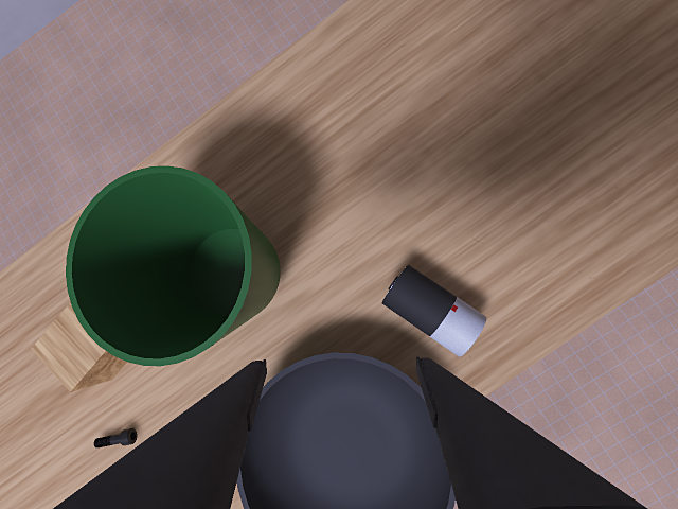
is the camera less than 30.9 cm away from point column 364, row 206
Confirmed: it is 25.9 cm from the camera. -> Yep
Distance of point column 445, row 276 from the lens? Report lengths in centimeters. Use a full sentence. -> Point column 445, row 276 is at a depth of 24.9 cm.
